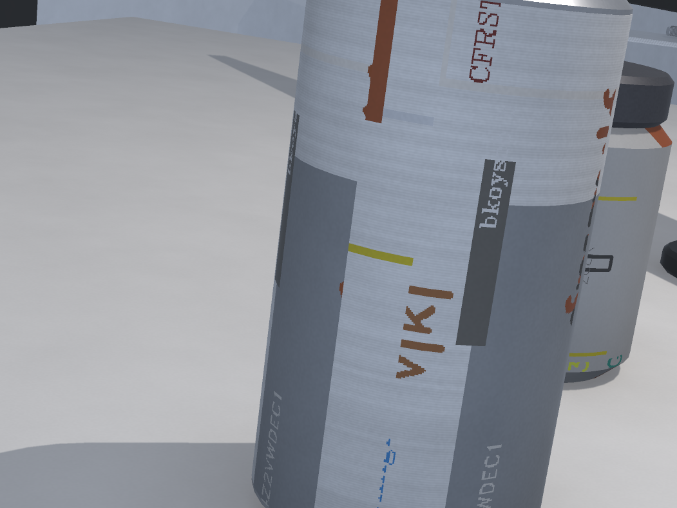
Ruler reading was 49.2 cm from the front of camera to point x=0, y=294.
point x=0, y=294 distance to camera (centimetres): 49.2
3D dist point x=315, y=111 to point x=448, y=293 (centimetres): 5.7
